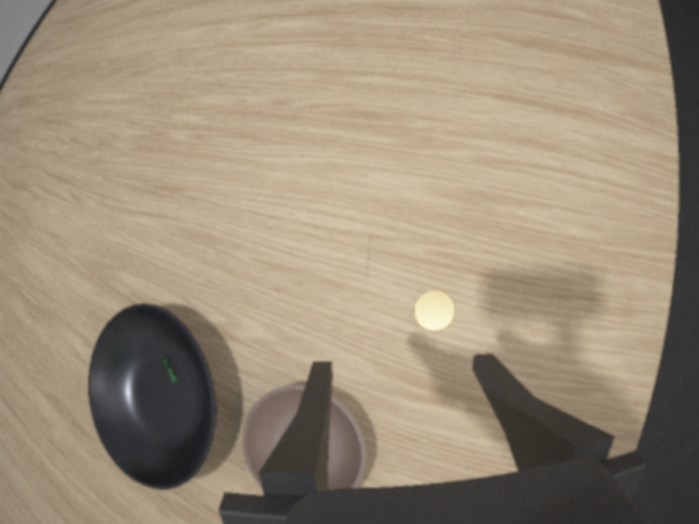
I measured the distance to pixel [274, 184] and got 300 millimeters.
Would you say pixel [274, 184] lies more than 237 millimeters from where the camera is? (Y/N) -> Y
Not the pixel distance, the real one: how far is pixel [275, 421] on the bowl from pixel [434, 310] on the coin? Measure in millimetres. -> 130
